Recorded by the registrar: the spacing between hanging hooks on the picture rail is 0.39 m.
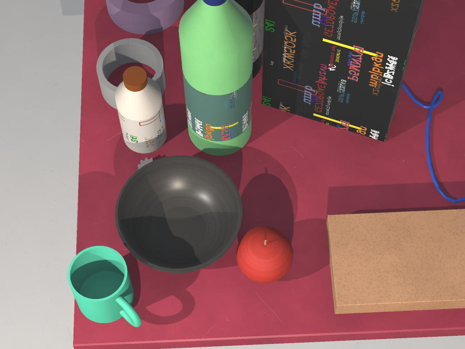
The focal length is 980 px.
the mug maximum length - 0.1 m
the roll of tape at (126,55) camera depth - 1.4 m
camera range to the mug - 1.3 m
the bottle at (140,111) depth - 1.3 m
